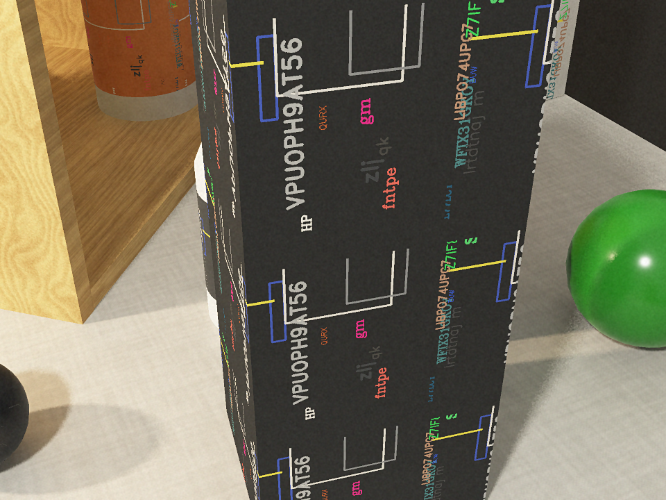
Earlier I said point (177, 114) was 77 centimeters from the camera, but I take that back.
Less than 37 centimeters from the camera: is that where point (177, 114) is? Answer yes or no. no
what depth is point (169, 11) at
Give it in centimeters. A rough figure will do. about 47 centimeters
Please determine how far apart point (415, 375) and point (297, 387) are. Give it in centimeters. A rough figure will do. about 3 centimeters
